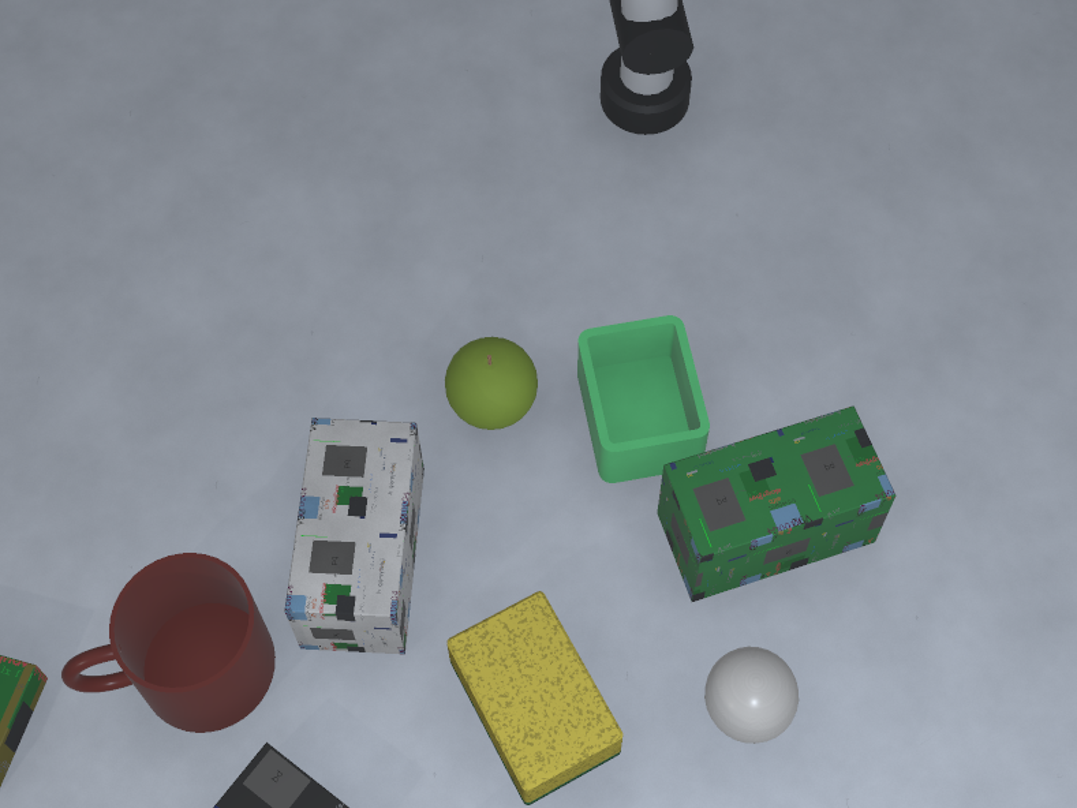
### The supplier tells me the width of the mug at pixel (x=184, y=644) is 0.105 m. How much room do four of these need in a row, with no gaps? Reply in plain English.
That would be 0.42 m.

